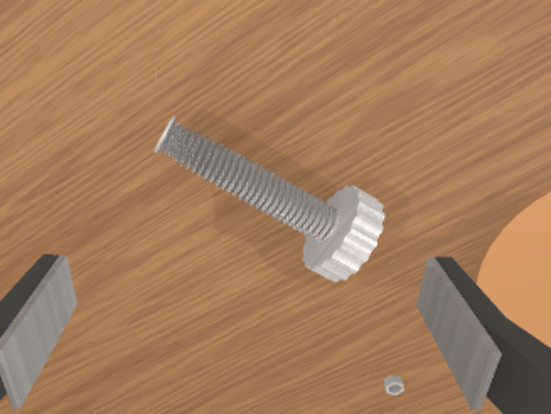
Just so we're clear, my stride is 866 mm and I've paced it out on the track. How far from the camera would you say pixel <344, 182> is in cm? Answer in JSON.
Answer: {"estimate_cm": 19.4}
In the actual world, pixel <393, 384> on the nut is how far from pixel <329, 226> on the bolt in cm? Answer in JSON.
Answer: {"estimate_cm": 12.1}
